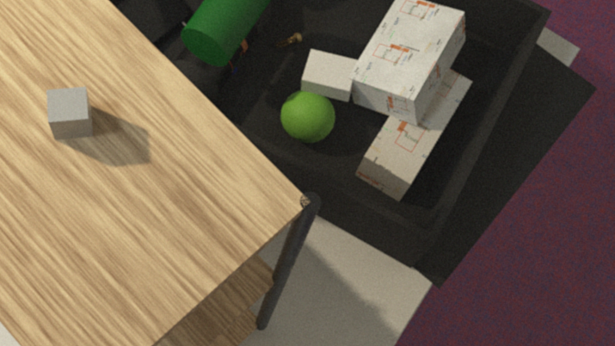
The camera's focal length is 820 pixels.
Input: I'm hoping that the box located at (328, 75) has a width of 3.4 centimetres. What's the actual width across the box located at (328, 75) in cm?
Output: 6.7
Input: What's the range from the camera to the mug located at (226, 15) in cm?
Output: 104.2
